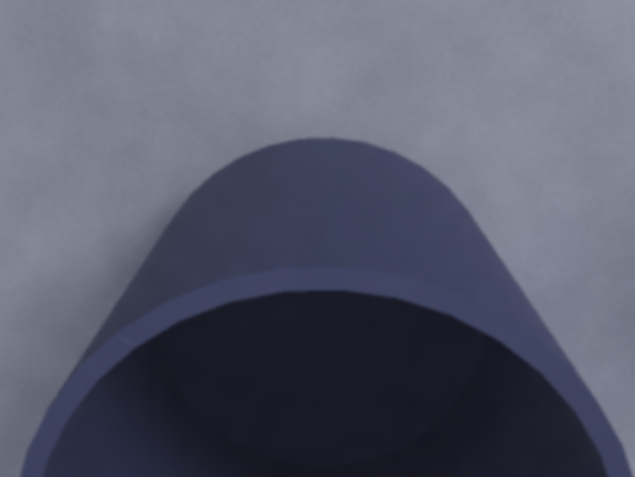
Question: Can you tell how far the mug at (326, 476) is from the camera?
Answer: 9.3 inches

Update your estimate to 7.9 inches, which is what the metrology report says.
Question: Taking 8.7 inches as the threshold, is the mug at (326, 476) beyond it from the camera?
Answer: No

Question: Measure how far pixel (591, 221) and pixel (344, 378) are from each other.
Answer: 2.3 inches

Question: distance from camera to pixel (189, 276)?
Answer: 4.3 inches

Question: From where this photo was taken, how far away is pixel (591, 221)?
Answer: 7.7 inches

